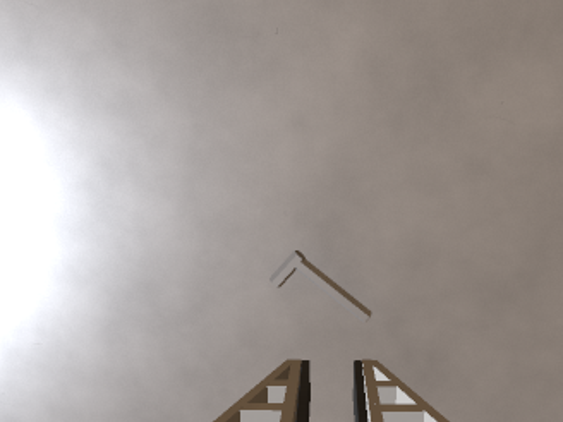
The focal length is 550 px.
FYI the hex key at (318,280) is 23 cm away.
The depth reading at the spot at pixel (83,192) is 24 cm.
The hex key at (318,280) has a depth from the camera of 23 cm.
